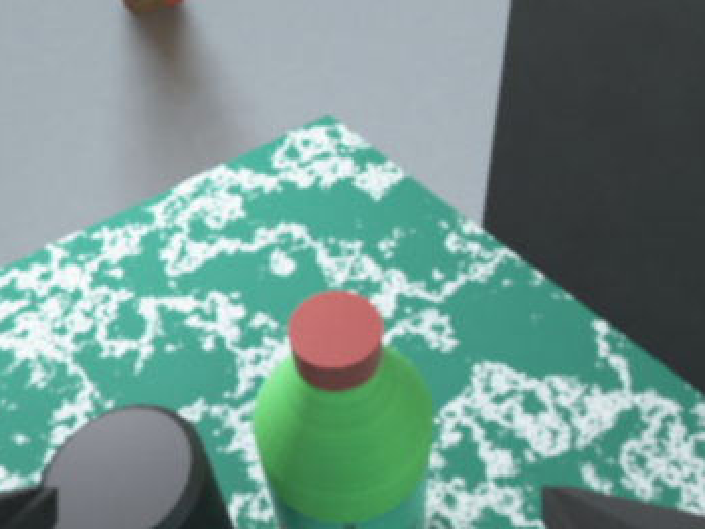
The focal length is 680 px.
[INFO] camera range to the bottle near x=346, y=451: 226 millimeters.
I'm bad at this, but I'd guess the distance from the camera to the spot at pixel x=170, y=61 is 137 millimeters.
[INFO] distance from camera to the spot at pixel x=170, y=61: 1824 millimeters.
